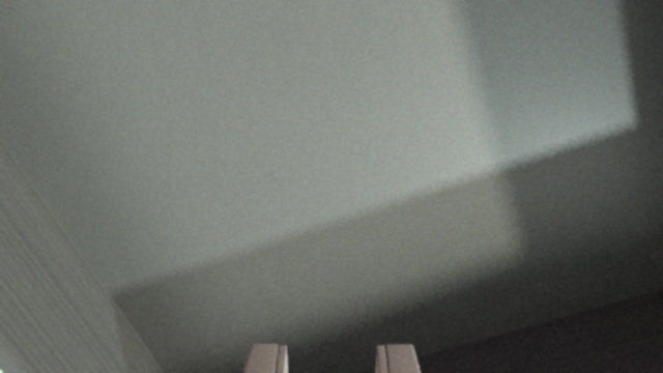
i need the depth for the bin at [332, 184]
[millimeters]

I'd estimate 234mm.

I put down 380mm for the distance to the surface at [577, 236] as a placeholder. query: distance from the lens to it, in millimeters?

I'd estimate 246mm.

